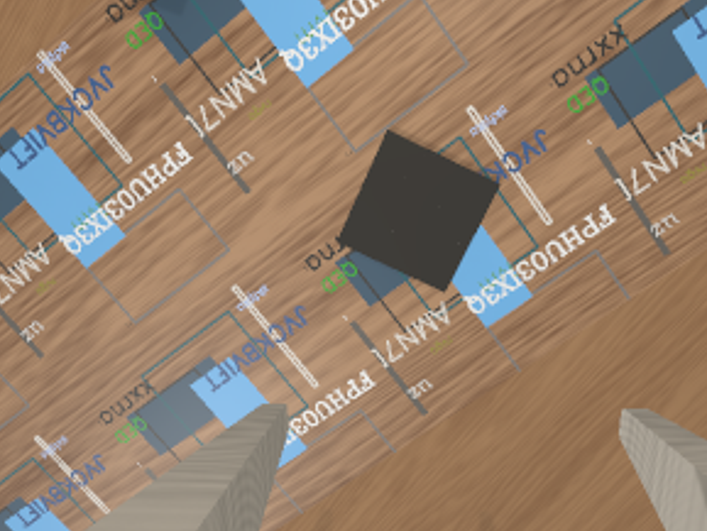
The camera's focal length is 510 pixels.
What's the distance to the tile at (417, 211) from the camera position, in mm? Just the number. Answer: 288
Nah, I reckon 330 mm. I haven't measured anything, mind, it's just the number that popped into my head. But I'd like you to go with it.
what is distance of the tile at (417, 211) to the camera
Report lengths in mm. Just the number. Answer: 288
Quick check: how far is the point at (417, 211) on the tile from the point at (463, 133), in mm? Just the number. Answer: 51
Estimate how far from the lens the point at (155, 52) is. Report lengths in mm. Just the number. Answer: 291
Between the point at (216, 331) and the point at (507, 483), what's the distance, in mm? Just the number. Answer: 210
